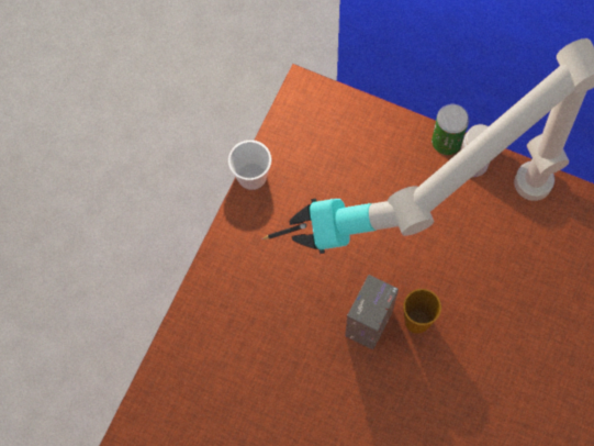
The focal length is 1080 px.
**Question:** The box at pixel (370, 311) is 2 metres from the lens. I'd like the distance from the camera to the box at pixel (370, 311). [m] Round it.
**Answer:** 2 metres

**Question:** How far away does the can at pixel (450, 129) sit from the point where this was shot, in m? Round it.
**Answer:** 2.2 metres

